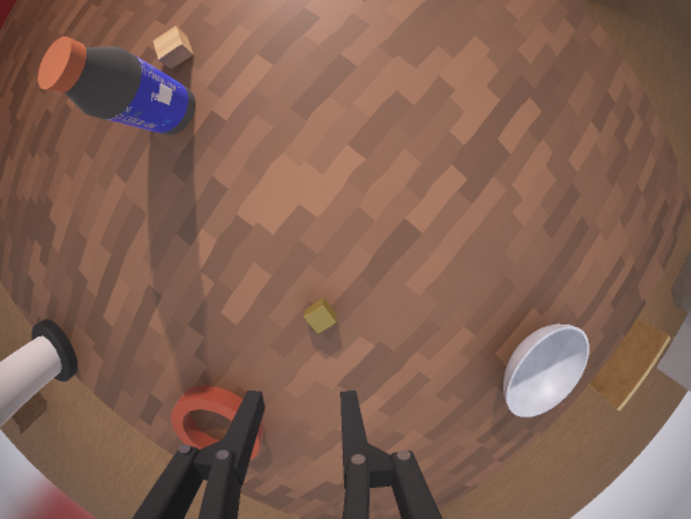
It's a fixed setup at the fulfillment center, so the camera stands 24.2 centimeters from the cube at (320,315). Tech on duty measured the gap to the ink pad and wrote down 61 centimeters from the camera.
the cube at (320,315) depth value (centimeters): 24.2
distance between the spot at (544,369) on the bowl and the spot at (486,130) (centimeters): 27.6
